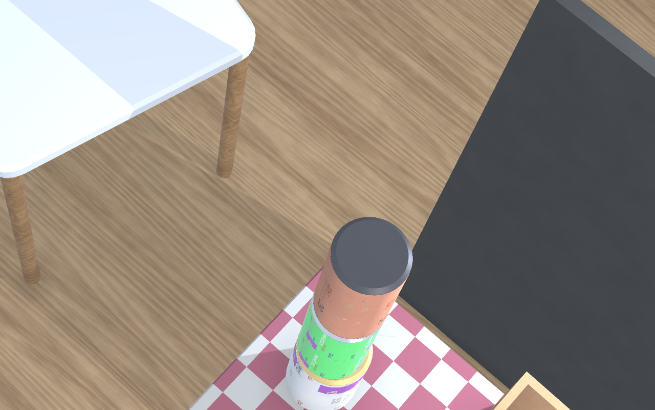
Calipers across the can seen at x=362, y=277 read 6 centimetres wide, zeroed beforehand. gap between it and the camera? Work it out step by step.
Real size = 6.0 cm (as stated)
Endpoints: (325, 260), (397, 296)
Size in pixels = √((397 − 325)² + (296 − 260)²) = 80 px
Focal length ≈ 1330 px
Distance = focal length × real size / size in pixels = 1330 × 6.0 / 80 = 99.8 cm
